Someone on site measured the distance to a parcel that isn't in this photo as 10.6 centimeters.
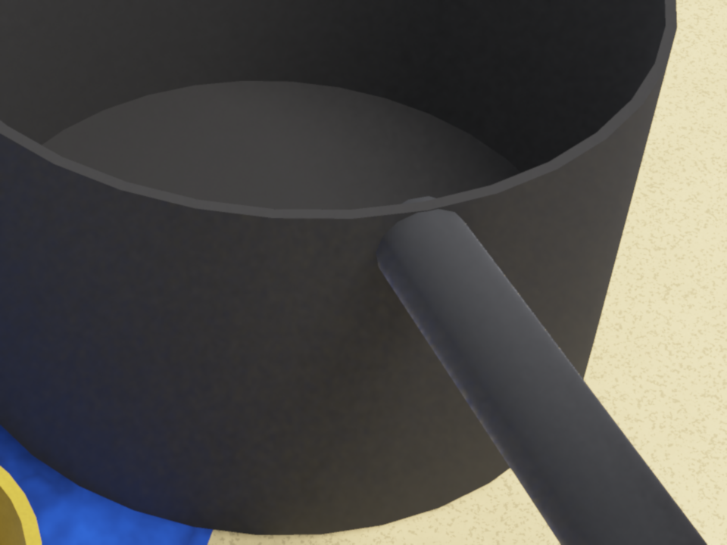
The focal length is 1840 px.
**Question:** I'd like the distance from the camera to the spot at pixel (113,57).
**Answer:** 59.2 centimeters from the camera.

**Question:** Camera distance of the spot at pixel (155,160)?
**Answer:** Looks like 58.7 centimeters.

